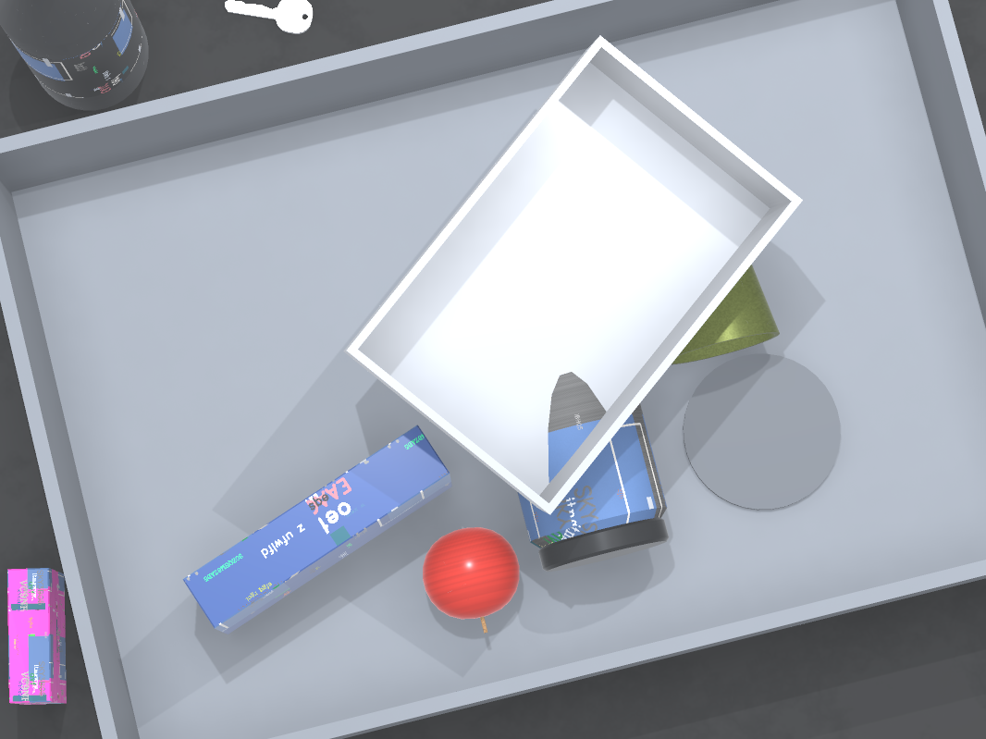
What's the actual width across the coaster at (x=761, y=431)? Approx. 10 centimeters
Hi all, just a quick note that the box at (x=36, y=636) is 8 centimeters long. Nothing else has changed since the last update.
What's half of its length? 4 centimeters
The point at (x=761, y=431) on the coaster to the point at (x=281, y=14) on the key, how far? Approx. 40 centimeters
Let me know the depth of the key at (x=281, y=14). Approx. 195 centimeters
